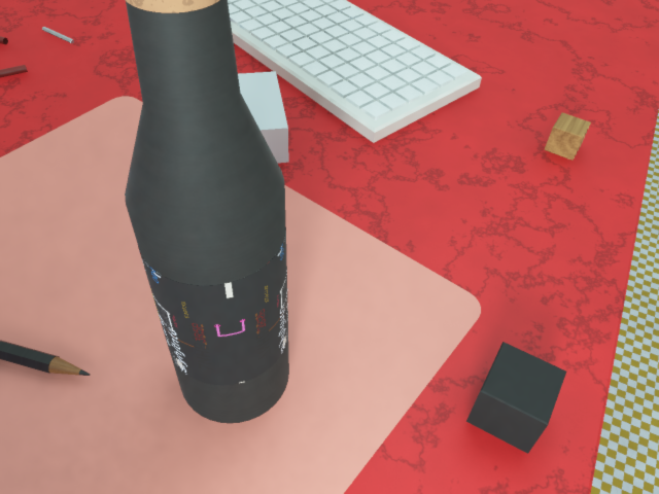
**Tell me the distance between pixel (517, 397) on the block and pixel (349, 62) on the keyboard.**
Roughly 13.5 inches

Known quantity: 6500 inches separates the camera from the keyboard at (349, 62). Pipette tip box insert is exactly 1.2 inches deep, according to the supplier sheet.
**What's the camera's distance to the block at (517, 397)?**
Roughly 11.3 inches

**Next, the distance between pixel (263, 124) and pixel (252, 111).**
Roughly 0.7 inches

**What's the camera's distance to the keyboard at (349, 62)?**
About 20.6 inches, going by the photo. Is 6500 inches a typo?

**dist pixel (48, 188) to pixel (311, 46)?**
Roughly 10.1 inches

